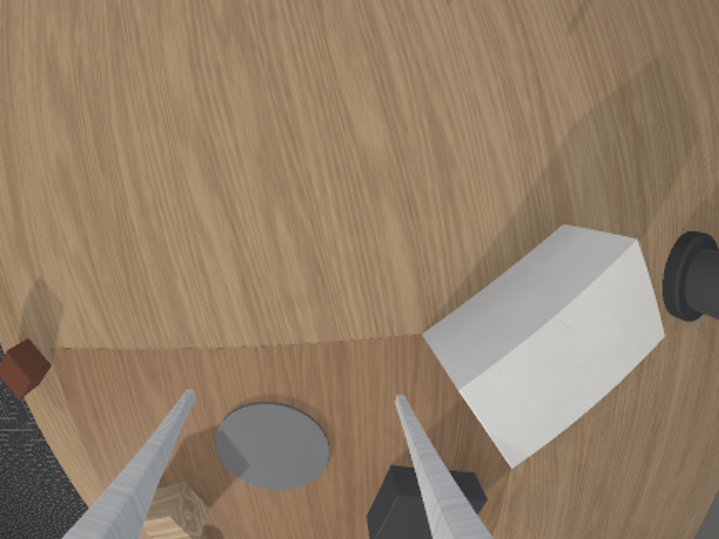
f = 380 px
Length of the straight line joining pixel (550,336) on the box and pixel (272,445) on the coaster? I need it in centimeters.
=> 22.2 cm
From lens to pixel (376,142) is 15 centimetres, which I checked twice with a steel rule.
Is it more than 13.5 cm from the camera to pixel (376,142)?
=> yes
